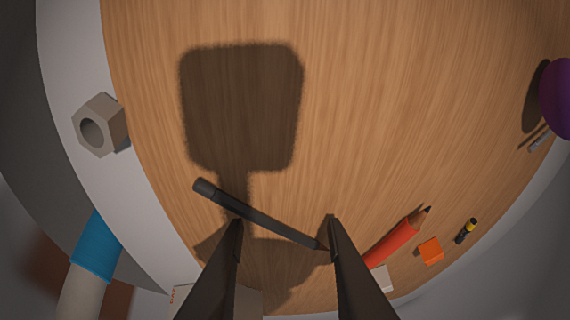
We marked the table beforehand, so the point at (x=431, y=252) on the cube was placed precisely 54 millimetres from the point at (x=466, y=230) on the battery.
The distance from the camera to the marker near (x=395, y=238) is 135 millimetres.
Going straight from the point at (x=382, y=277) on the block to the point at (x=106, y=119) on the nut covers 258 millimetres.
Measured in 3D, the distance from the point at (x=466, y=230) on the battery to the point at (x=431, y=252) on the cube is 54 millimetres.
